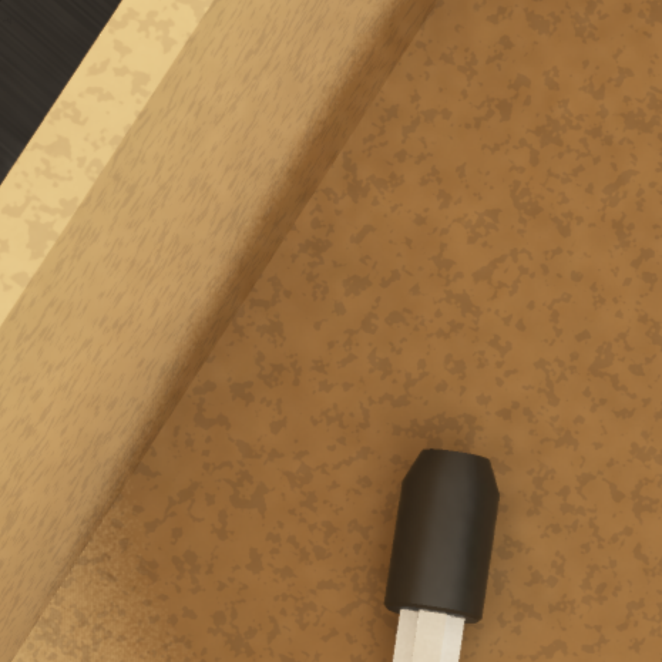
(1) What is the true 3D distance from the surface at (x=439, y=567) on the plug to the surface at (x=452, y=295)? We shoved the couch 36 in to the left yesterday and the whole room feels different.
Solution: 2.2 in
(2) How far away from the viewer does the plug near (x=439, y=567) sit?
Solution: 30.7 in
